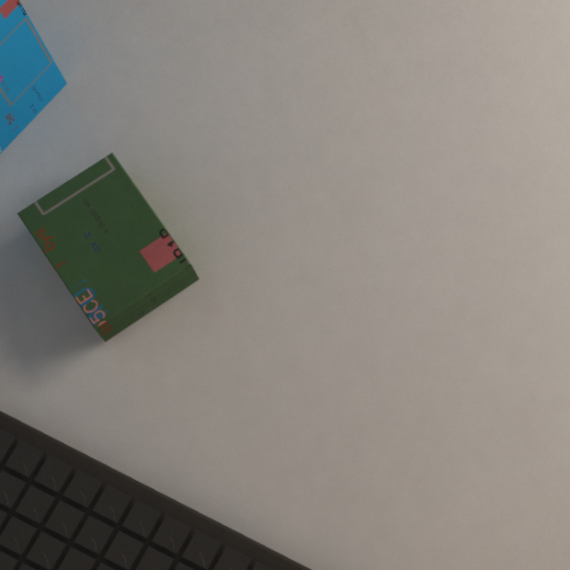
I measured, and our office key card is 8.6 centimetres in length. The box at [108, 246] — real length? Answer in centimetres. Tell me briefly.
around 9.2 centimetres

